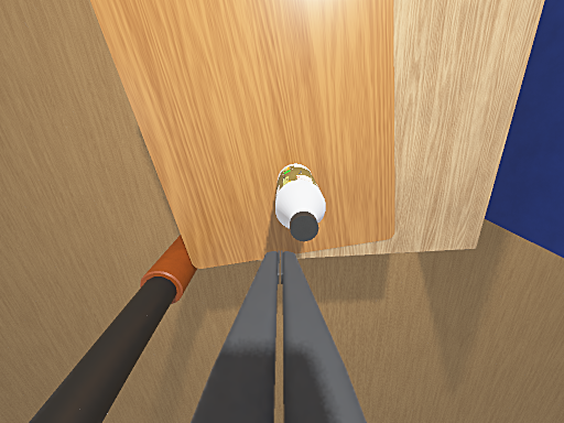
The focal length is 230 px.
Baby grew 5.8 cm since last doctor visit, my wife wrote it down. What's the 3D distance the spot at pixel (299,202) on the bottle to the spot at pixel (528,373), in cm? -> 238.3 cm
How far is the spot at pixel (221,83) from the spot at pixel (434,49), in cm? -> 32.8 cm
